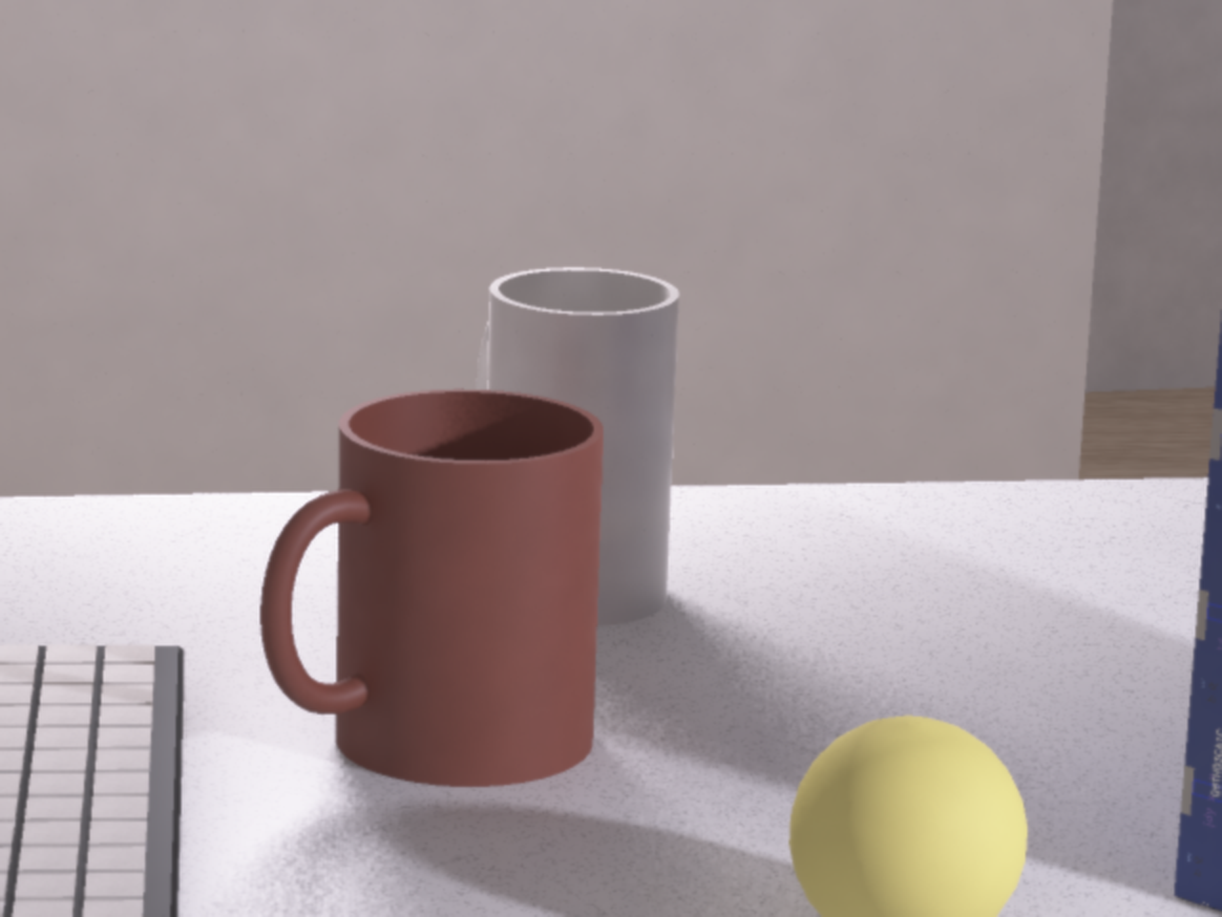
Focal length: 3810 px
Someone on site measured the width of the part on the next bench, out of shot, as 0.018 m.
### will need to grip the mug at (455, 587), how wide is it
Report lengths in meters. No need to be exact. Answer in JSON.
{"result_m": 0.11}

